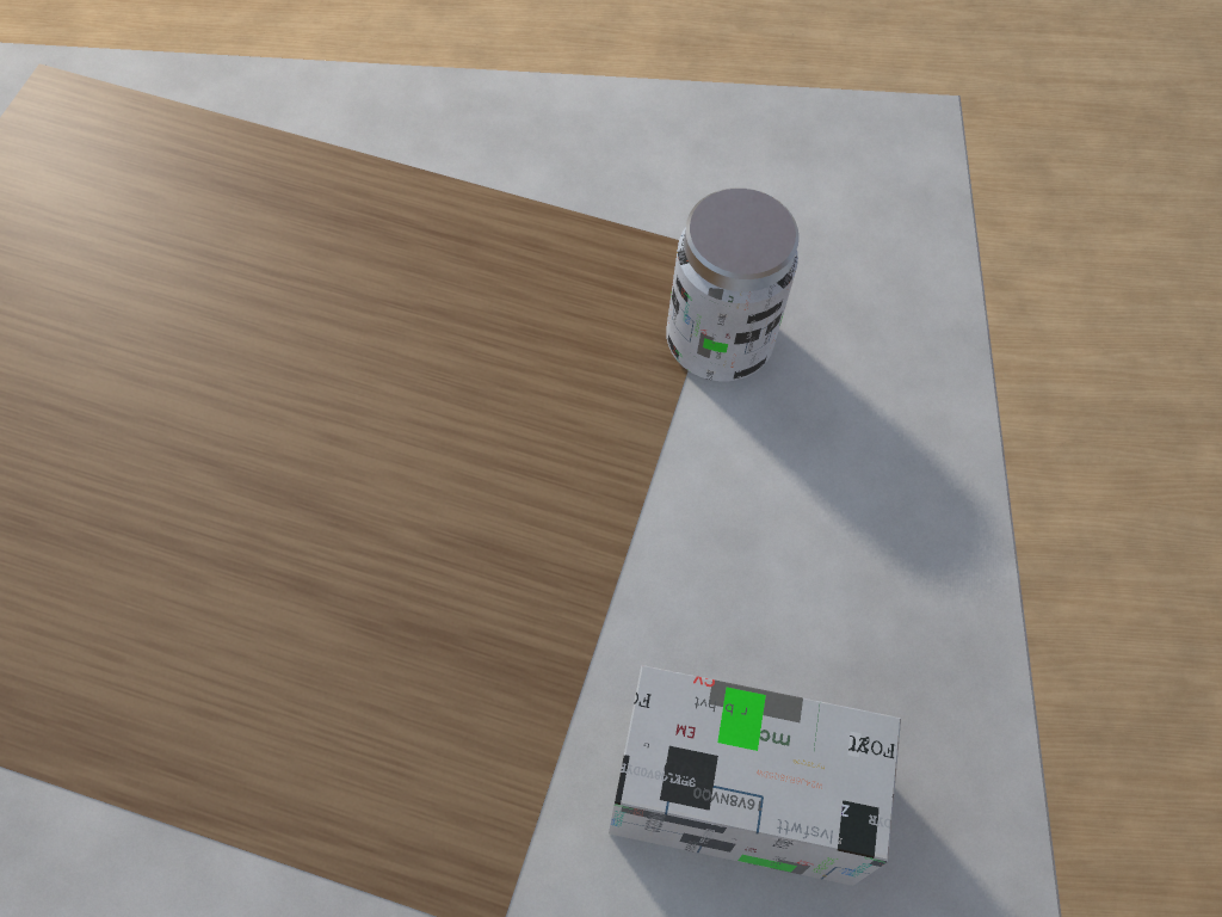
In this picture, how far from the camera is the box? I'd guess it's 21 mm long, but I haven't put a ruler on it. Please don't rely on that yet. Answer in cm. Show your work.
Actual size ≈ 12.2 cm
Endpoints: (624, 750), (893, 805)
Apparent size = √((893 - 624)² + (805 - 750)²) = 275 px
Focal length ≈ 1230 px
Distance from the camera = focal length · actual size / apparent size = 1230 · 12.2 / 275 = 54.6 cm
